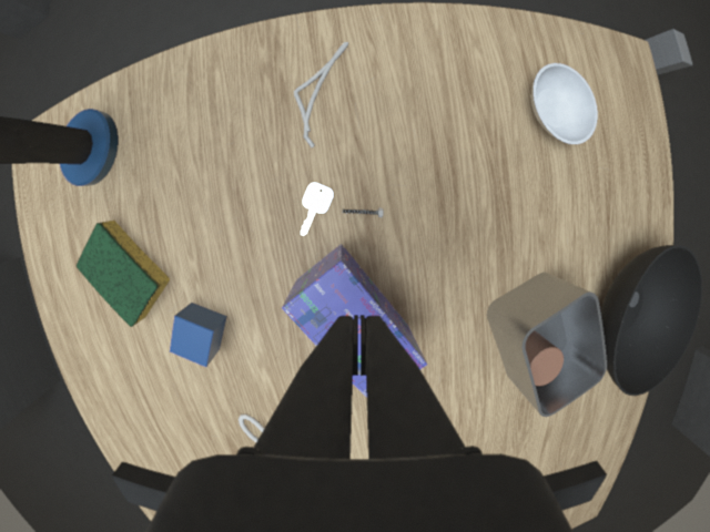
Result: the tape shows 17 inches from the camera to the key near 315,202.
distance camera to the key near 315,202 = 17 inches.
